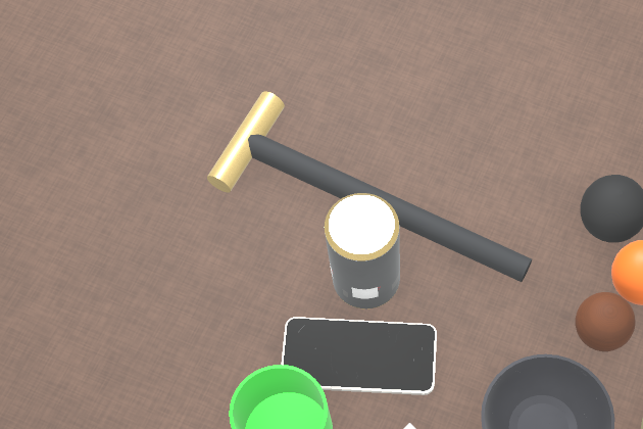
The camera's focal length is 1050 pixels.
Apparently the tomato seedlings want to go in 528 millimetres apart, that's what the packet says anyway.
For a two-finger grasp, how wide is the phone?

69 millimetres

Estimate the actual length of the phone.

145 millimetres

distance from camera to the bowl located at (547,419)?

992 millimetres

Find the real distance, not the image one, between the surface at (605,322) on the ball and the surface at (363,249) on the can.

235 millimetres

